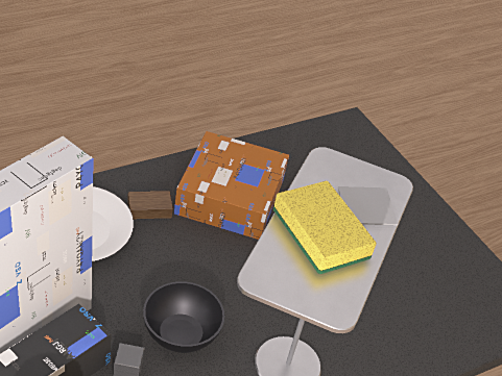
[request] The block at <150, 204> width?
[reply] 4.5 centimetres
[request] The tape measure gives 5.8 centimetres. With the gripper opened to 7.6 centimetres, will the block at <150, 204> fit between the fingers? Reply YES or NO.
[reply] YES
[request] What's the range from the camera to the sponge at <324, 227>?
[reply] 121.6 centimetres
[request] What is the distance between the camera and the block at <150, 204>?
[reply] 174.7 centimetres
